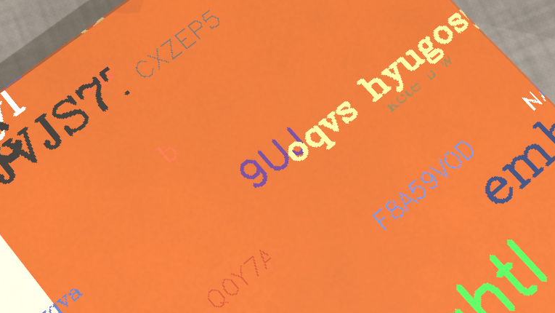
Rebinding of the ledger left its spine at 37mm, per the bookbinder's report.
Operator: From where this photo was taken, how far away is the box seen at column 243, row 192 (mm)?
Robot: roughly 189mm
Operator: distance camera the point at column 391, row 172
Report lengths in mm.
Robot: roughly 193mm
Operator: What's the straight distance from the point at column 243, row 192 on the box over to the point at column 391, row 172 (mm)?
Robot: roughly 27mm
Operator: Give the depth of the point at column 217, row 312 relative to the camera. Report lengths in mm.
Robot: roughly 183mm
